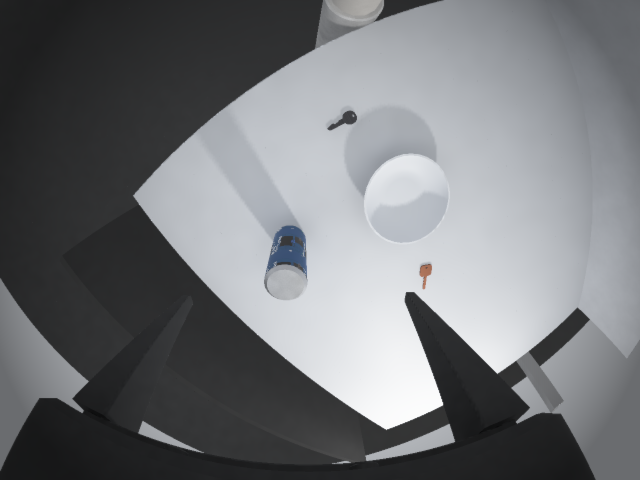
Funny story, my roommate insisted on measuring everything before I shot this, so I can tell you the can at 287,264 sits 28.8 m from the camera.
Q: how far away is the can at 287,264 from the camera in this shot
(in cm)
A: That 28.8 m doesn't fit this picture. I'd estimate 28.8 centimeters.
